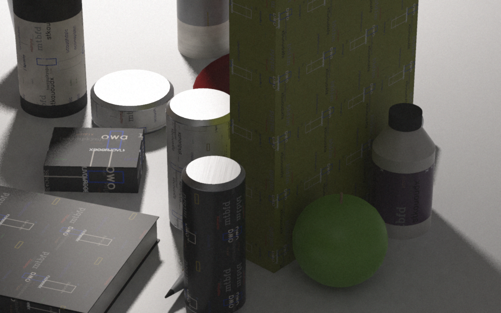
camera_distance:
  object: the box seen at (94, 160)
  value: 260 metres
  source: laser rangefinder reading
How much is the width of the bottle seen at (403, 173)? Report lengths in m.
0.06 metres

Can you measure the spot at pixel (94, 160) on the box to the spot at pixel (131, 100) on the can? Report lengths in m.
0.11 metres

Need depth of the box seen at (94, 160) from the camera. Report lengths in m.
260 metres can't be right. It looks like about 1.65 metres.

